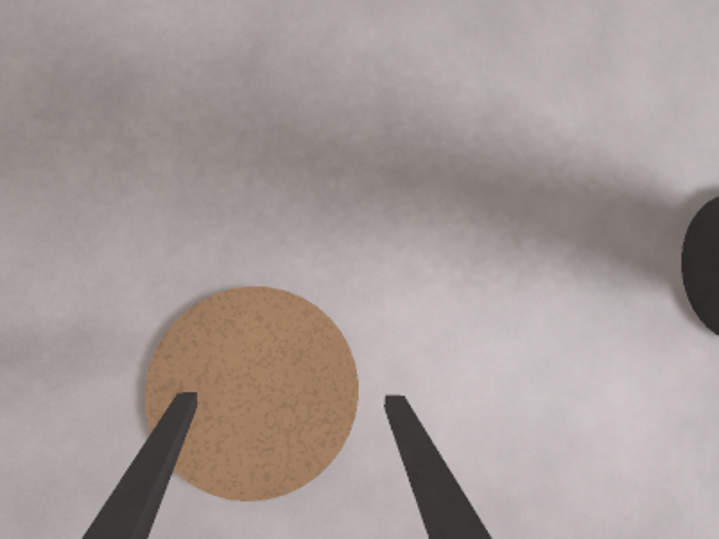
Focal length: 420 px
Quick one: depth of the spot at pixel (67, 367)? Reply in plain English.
That's 152mm.
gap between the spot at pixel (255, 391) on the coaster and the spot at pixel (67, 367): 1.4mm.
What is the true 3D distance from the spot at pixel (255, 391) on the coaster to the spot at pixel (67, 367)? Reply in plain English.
About 77mm, going by the photo. Is 1.4mm a typo?
